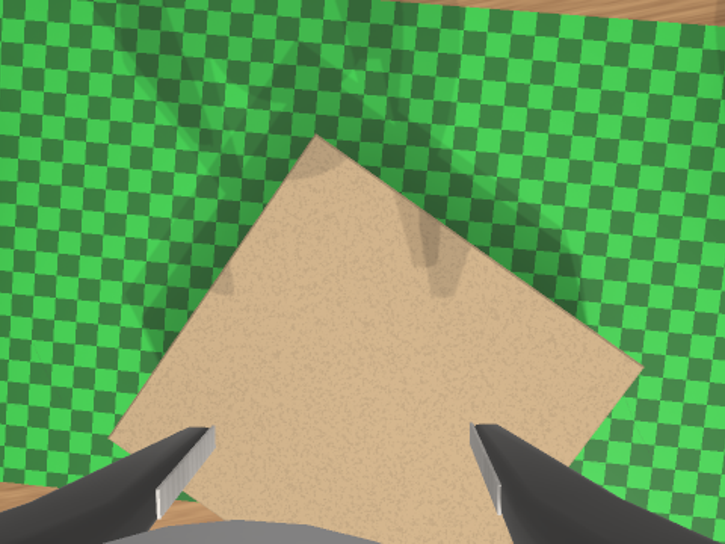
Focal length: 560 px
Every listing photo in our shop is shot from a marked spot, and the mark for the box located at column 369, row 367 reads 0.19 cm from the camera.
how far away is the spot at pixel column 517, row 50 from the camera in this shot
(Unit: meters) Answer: about 0.233 meters
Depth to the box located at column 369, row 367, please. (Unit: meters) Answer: About 0.189 meters, going by the photo. Is 0.19 cm a typo?
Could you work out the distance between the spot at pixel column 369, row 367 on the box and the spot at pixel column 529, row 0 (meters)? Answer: about 0.168 meters
